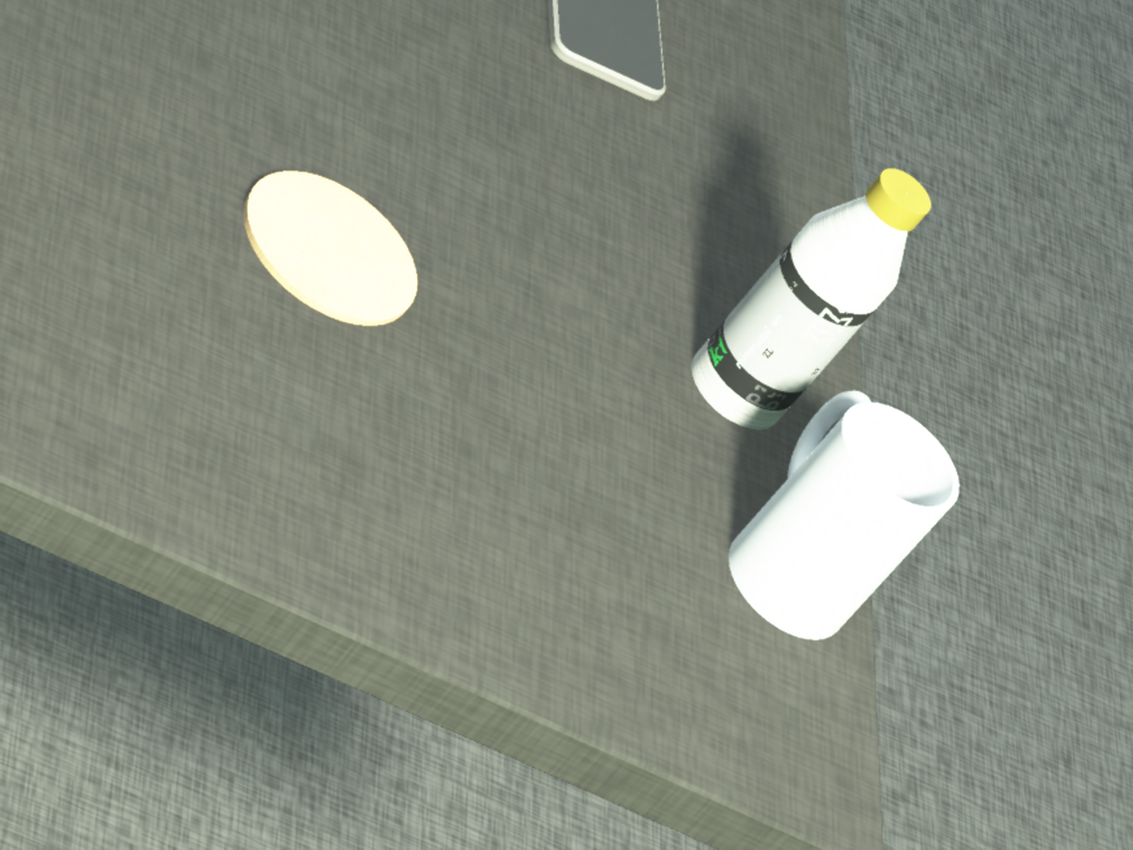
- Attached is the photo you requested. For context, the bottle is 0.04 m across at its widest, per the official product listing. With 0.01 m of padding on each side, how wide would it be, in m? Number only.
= 0.06
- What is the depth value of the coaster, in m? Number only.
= 1.96
